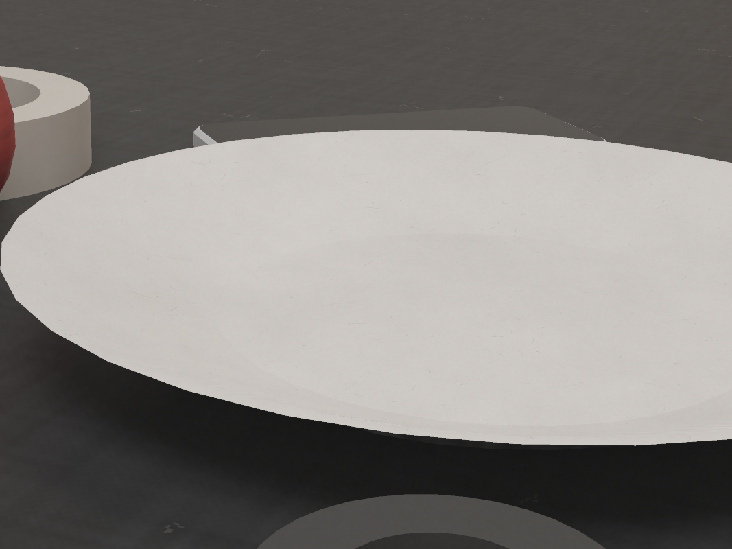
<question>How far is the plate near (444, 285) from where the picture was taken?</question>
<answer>Approximately 0.38m</answer>
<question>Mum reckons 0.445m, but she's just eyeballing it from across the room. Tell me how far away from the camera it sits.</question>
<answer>Approximately 0.38m</answer>
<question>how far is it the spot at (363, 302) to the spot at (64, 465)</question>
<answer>Approximately 0.105m</answer>
